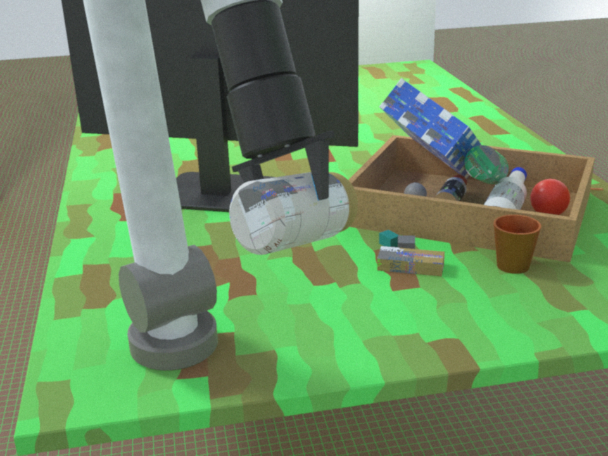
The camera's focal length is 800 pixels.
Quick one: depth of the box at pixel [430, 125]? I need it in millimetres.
1394 millimetres
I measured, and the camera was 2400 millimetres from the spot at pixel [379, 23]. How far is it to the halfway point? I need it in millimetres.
1200 millimetres
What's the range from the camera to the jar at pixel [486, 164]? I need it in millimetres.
1357 millimetres
